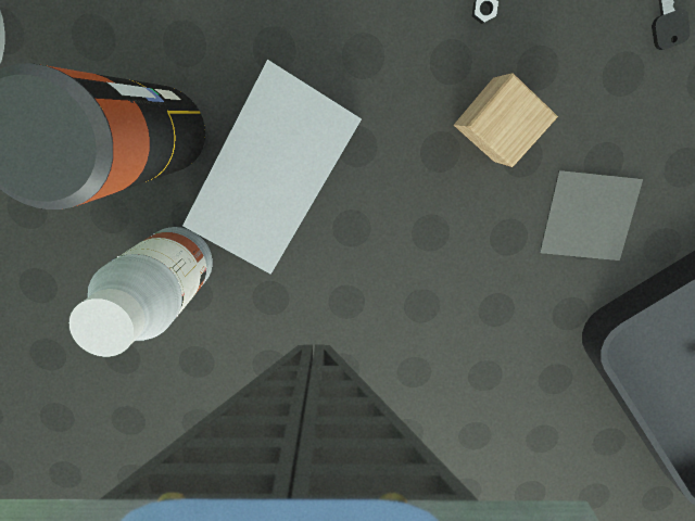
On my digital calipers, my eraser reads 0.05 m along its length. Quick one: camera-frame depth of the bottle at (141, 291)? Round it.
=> roughly 0.24 m
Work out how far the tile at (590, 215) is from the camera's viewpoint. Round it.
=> roughly 0.32 m
